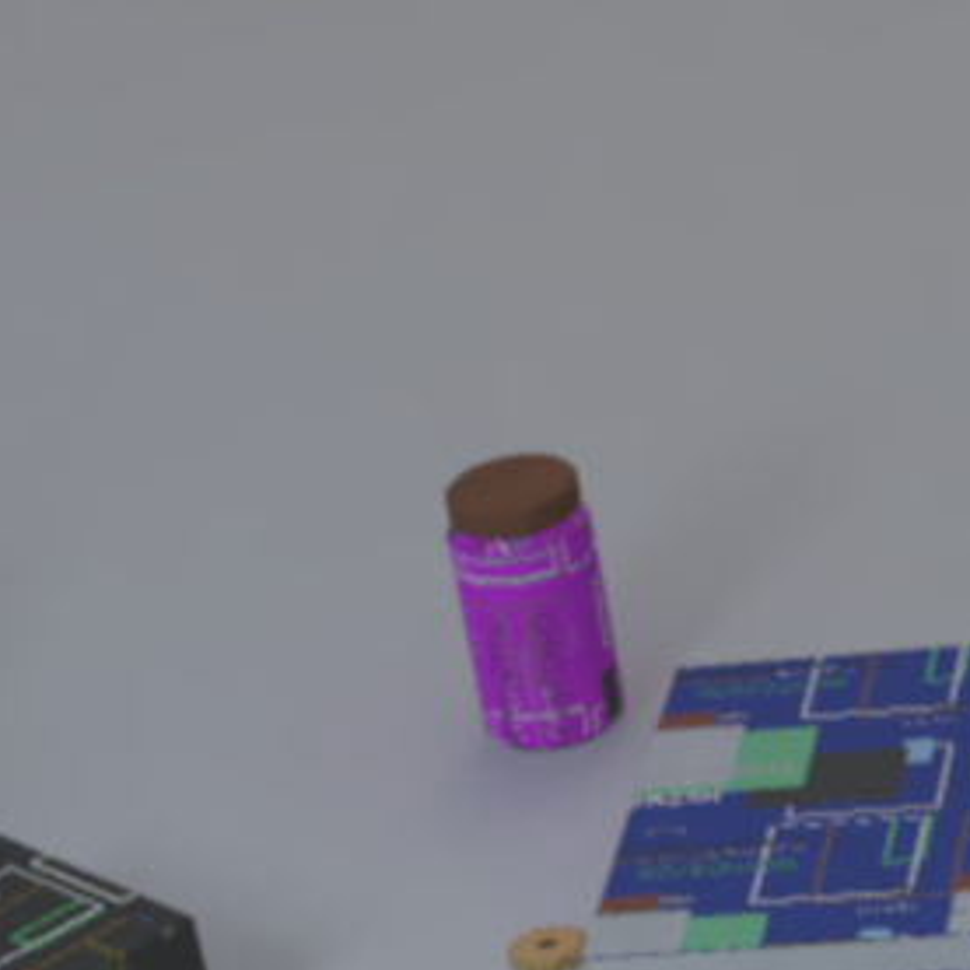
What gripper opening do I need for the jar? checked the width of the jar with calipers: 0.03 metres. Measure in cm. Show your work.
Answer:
True span = 3.0 cm (as stated)
So the width is 3.0 cm.
